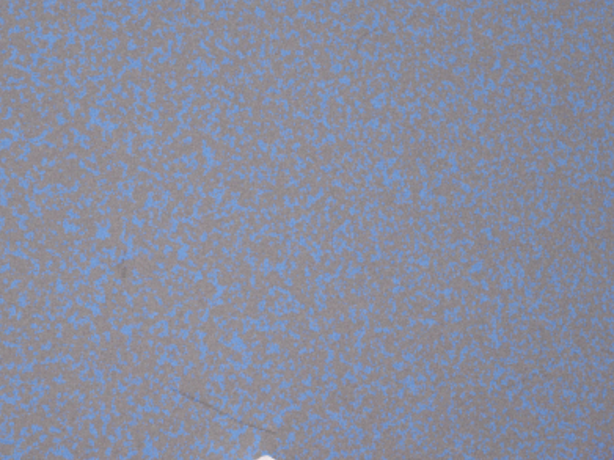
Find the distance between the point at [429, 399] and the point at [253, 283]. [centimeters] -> Measured point to point, the point at [429, 399] and the point at [253, 283] are 7.6 cm apart.
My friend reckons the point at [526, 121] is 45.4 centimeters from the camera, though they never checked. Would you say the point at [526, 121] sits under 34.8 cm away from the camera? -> Yes.
